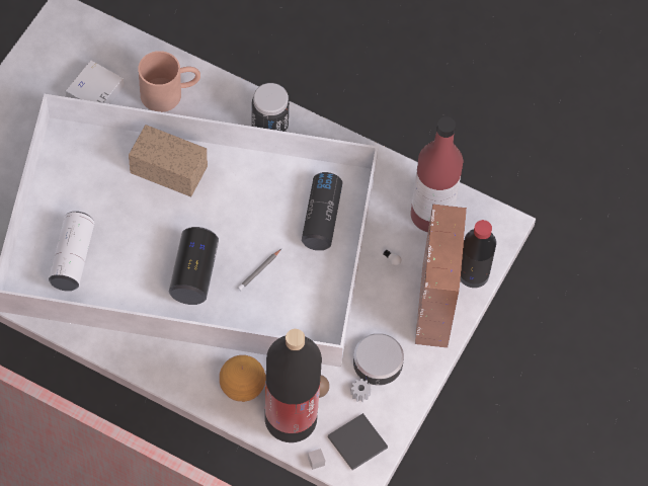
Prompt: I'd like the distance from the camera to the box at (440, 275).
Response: 3.44 m

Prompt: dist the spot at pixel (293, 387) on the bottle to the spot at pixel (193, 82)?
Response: 0.74 m

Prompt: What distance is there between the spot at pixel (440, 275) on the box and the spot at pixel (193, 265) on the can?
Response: 0.44 m

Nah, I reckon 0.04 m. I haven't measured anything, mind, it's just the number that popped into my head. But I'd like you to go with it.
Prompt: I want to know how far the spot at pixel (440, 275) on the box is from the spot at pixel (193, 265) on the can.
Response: 0.44 m

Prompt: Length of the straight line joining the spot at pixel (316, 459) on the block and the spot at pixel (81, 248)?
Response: 0.55 m

